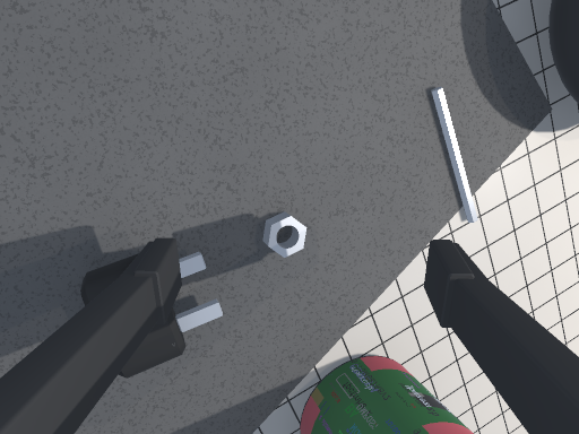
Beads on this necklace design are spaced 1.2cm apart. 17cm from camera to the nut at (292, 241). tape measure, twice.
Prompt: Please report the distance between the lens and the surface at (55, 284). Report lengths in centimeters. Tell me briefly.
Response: 15cm.

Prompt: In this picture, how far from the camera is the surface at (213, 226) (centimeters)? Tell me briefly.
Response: That's 16cm.

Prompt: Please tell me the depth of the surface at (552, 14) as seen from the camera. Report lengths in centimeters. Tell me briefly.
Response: Depth: 17cm.

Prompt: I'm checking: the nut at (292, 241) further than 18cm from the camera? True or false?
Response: False

